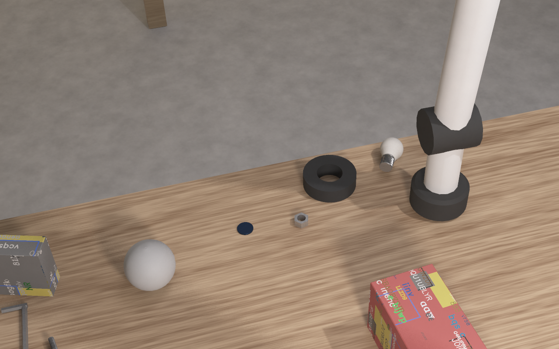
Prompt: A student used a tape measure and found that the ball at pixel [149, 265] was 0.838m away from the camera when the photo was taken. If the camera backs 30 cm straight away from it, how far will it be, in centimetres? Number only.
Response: 113.8

